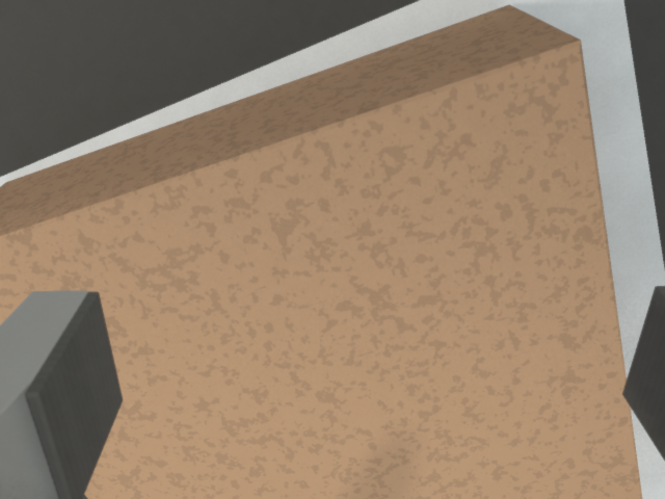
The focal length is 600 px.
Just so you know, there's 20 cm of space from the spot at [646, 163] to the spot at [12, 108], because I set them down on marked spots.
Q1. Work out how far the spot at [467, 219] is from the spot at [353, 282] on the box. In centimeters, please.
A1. Approximately 3.1 cm

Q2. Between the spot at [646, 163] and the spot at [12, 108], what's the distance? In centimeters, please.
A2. 20 cm

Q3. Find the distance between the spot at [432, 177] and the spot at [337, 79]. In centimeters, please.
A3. Approximately 4.5 cm

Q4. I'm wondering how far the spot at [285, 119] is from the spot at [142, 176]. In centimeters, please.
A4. Approximately 3.7 cm

